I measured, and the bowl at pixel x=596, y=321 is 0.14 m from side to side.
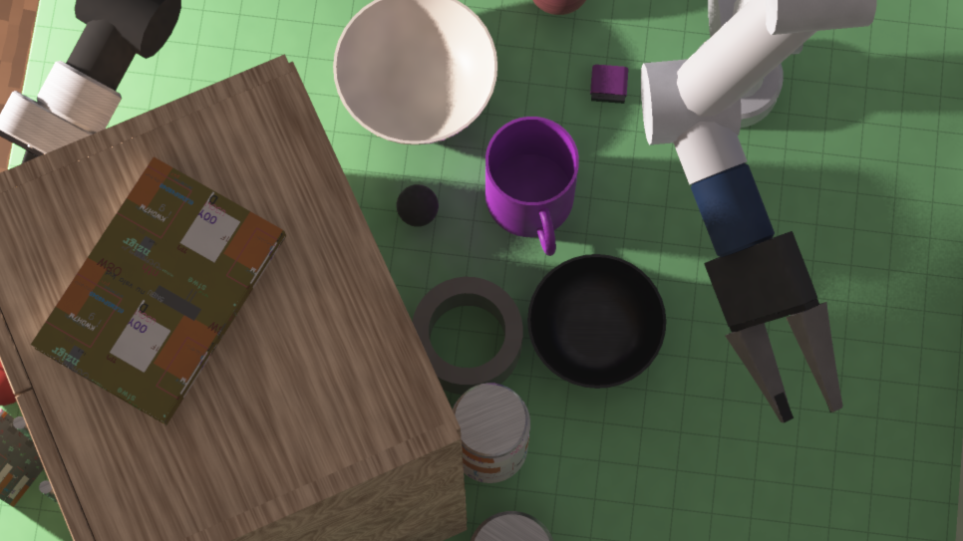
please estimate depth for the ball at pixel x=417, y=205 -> 1.95 m
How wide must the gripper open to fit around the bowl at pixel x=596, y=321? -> 0.14 m
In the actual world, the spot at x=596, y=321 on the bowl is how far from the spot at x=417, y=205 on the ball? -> 0.22 m
